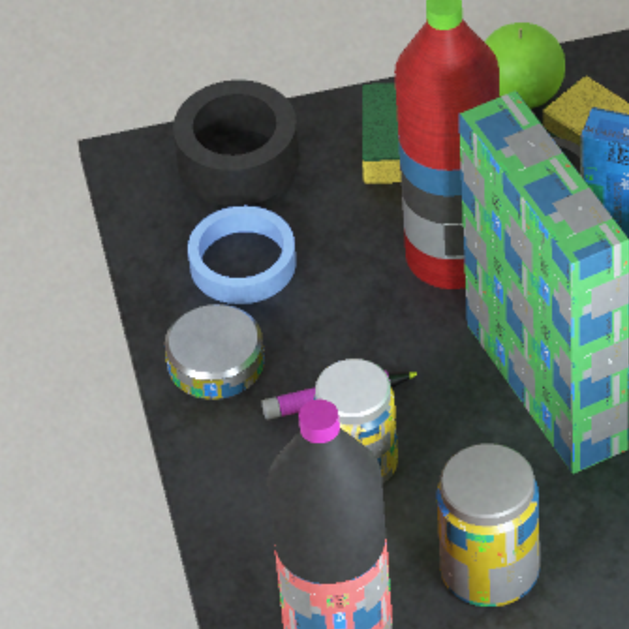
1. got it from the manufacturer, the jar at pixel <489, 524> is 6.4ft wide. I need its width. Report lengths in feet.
About 0.3ft, going by the photo. Is 6.4ft a typo?
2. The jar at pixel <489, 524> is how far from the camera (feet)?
The jar at pixel <489, 524> sits about 9.7ft away.
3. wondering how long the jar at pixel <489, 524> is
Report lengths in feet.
0.5ft end to end.
